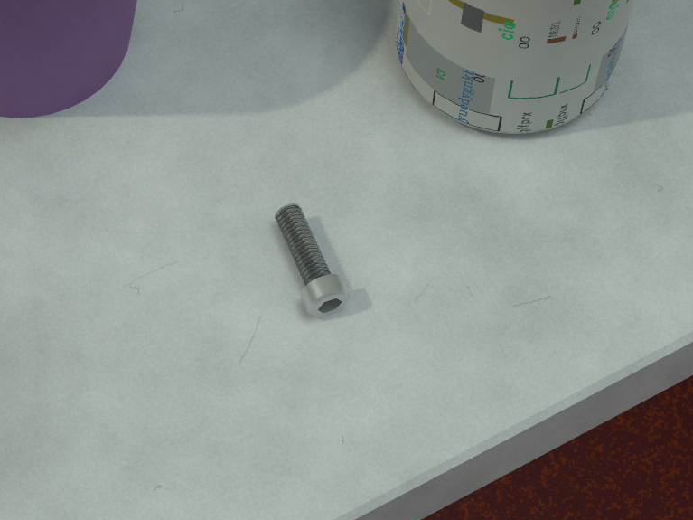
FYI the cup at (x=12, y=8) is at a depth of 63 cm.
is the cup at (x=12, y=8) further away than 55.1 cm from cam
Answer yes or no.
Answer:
yes
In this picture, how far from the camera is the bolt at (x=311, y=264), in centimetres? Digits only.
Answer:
66.5
